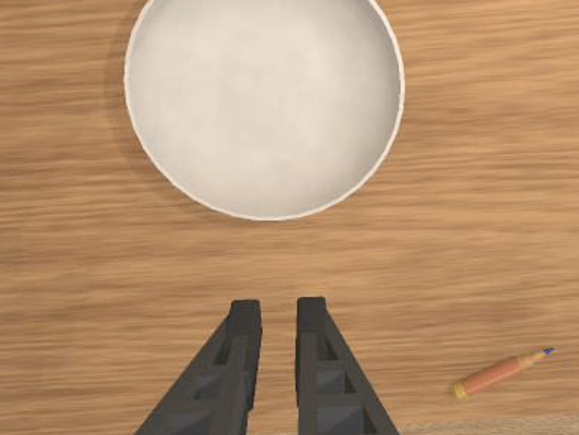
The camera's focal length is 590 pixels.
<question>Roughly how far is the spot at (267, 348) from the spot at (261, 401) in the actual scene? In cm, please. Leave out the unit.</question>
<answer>6.3</answer>
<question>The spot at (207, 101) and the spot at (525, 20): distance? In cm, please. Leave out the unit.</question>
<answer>24.3</answer>
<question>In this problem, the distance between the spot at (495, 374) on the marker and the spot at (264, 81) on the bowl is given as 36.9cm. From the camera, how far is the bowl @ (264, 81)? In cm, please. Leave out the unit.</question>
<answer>48.3</answer>
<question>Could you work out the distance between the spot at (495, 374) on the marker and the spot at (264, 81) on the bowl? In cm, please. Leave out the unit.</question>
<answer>36.9</answer>
